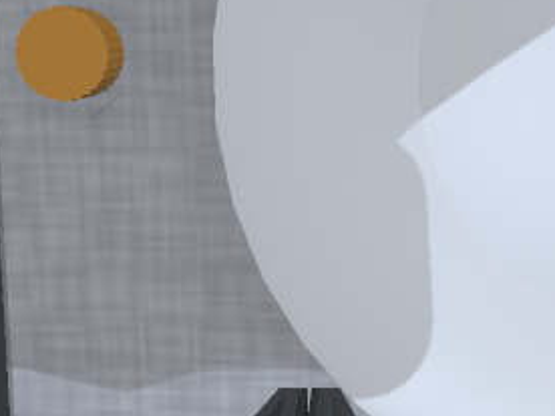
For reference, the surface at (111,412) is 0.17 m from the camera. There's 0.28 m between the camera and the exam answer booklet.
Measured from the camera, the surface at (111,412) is 0.17 m away.
